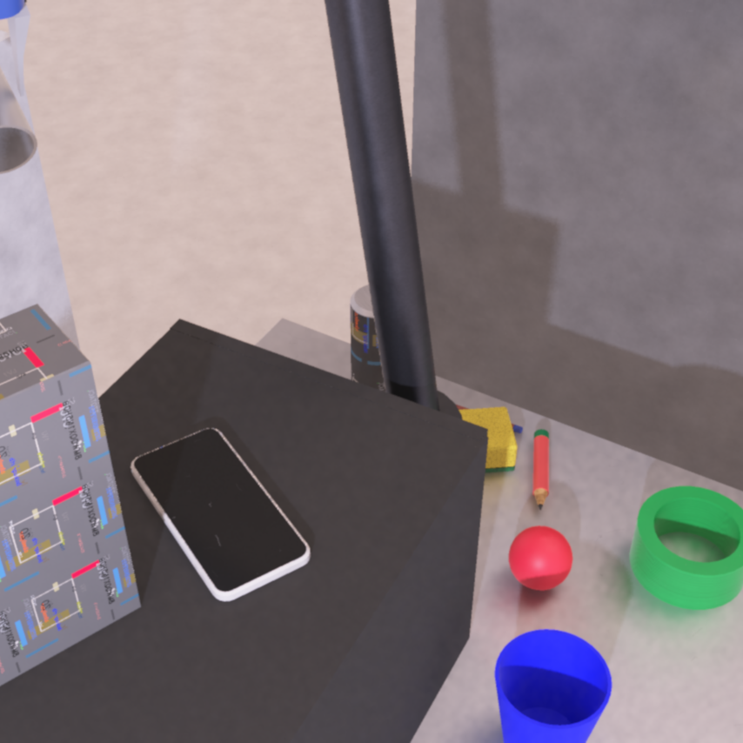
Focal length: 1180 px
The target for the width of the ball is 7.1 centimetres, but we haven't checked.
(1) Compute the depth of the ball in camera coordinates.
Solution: 102.5 centimetres.
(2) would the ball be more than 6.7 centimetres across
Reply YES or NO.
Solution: NO.
